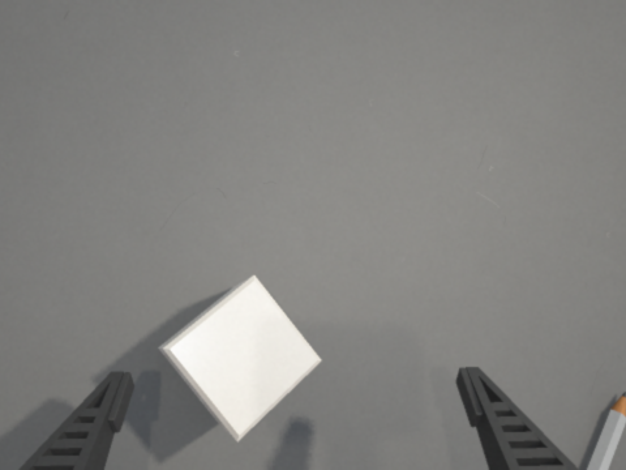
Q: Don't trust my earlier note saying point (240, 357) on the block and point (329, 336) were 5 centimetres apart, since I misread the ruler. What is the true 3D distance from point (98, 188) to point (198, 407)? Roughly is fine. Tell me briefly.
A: Approximately 9 centimetres.
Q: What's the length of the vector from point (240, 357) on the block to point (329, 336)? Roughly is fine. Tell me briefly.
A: Around 6 centimetres, point to point.
